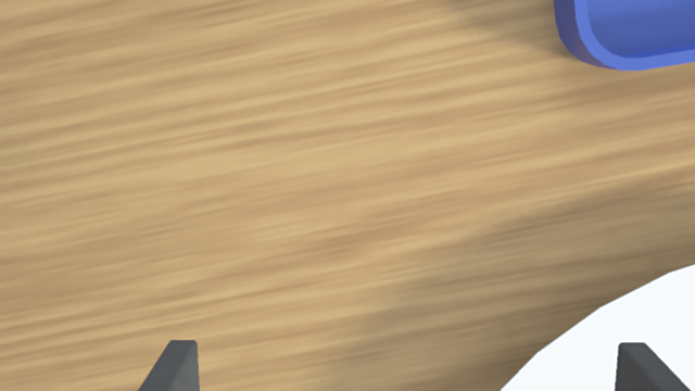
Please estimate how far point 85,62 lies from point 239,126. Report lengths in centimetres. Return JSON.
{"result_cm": 5.2}

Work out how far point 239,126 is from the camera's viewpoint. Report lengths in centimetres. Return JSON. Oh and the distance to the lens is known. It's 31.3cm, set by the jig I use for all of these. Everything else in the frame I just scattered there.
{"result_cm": 31.3}

